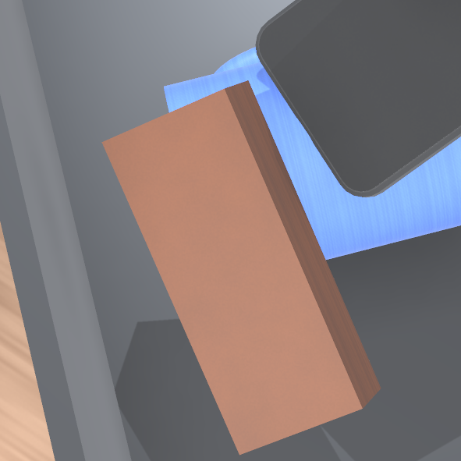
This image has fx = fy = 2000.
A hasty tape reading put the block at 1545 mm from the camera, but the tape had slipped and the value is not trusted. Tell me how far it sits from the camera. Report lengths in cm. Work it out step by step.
Real size ≈ 12.0 cm
Endpoints: (174, 110), (313, 426)
Apparent size = sqrt((313 - 174)^2 + (426 - 110)^2) = 345 px
Depth = focal length * real size / apparent size = 2000 * 12.0 / 345 = 69.6 cm
